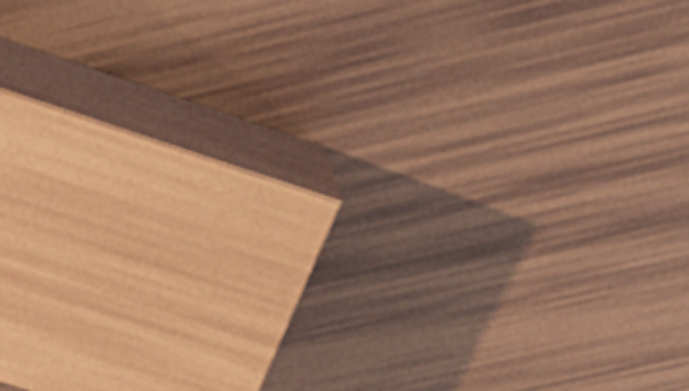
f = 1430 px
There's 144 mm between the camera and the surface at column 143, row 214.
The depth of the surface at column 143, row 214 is 144 mm.
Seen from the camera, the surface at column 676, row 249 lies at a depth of 172 mm.
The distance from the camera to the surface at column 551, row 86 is 163 mm.
